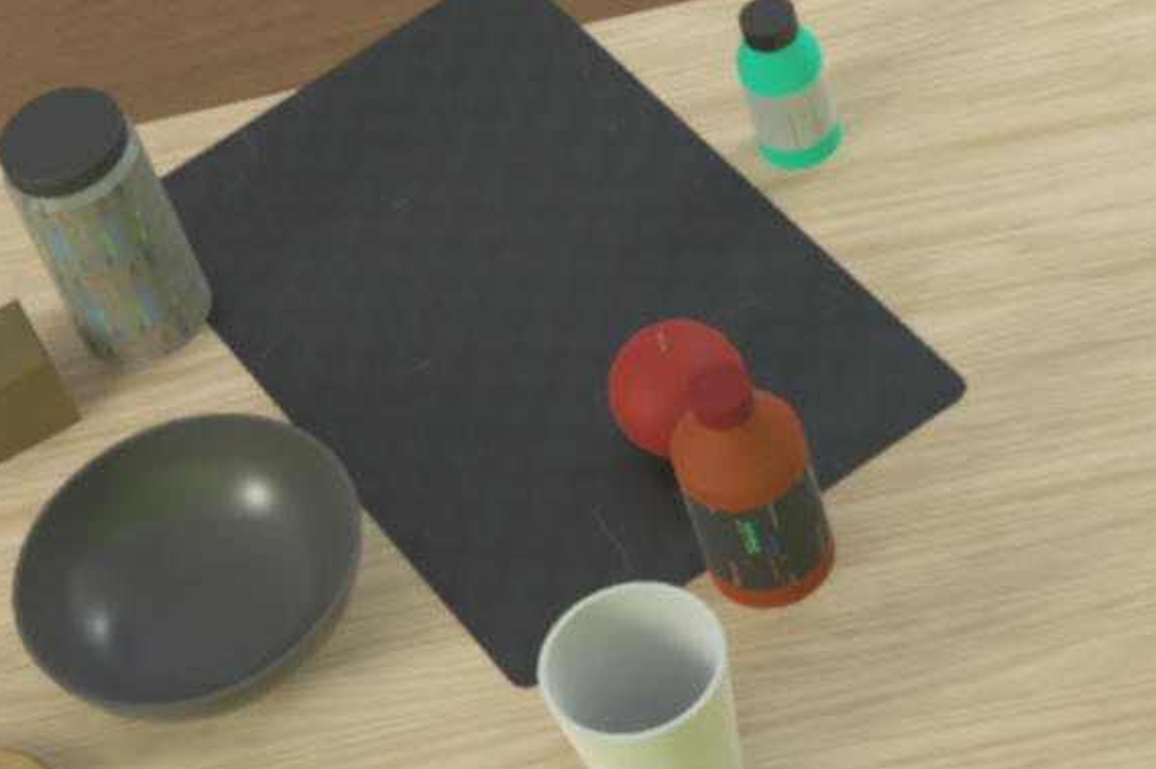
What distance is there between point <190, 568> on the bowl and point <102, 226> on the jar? 0.6 feet
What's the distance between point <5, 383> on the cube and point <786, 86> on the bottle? 1.4 feet
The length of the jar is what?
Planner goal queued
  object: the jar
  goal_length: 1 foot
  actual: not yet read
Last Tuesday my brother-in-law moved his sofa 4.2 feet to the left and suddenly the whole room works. 0.5 feet
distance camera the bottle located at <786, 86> 6.2 feet
